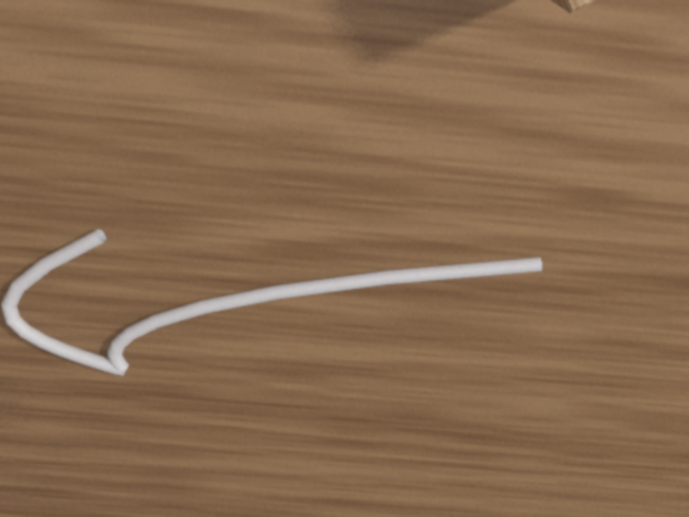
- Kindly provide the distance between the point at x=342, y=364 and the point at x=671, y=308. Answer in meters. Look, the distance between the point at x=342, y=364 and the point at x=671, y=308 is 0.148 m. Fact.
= 0.148
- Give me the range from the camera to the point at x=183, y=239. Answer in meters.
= 0.301
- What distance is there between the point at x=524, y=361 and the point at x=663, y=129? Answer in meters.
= 0.117
